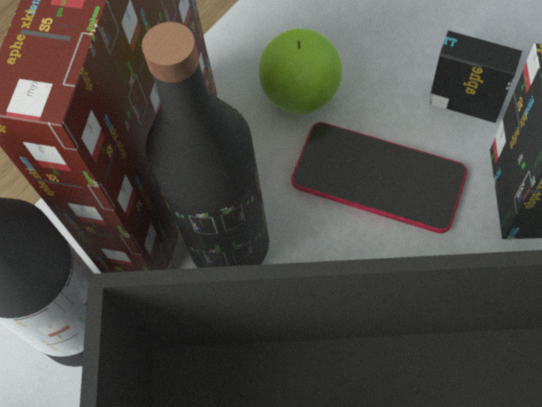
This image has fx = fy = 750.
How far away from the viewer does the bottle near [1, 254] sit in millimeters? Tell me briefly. The depth of the bottle near [1, 254] is 477mm.
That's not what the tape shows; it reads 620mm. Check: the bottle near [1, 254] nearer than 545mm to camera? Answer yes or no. No
